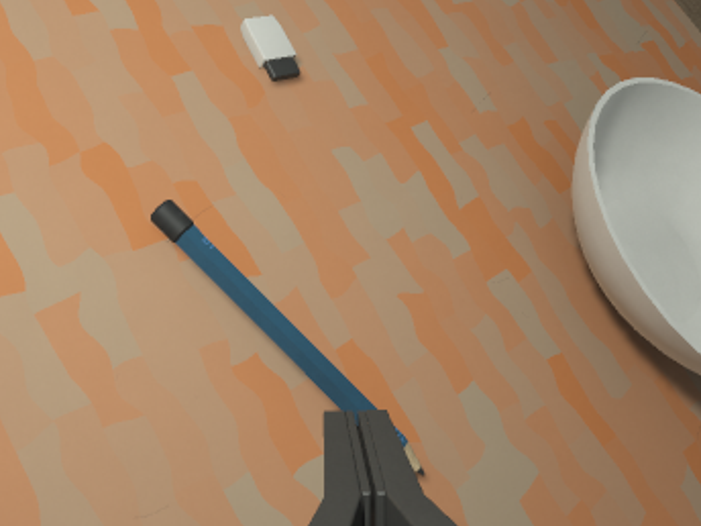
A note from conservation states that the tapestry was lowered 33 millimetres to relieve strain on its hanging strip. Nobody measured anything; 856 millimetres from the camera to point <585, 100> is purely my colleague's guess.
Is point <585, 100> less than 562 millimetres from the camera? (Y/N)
Y.
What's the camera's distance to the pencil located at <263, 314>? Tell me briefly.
241 millimetres from the camera.
